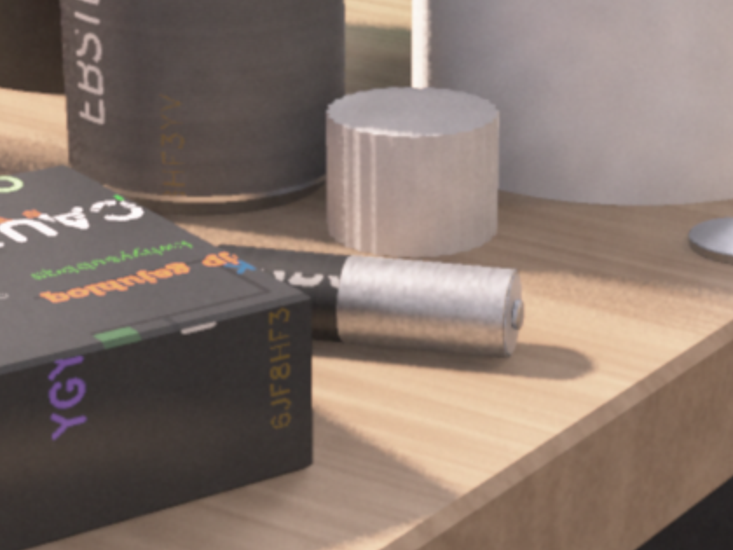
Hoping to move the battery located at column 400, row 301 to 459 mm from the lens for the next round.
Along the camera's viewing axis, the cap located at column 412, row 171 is 450 mm out.
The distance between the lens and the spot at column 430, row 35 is 499 mm.
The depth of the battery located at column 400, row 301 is 407 mm.
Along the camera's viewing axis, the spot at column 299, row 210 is 480 mm out.
